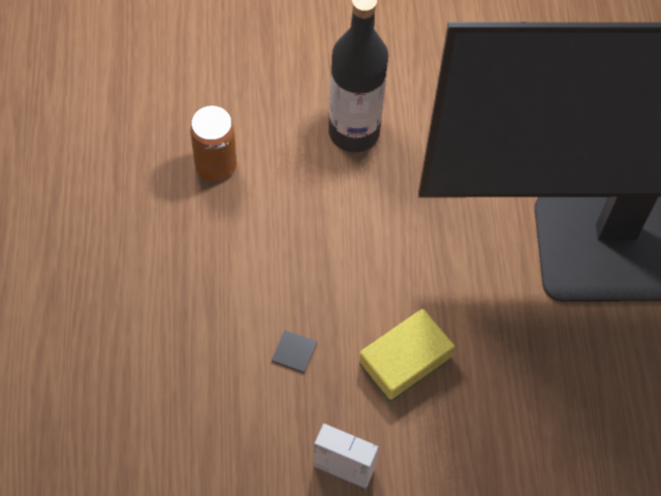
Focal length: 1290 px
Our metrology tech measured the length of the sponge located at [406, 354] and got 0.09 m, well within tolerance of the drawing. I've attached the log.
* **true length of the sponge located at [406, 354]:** 0.09 m.
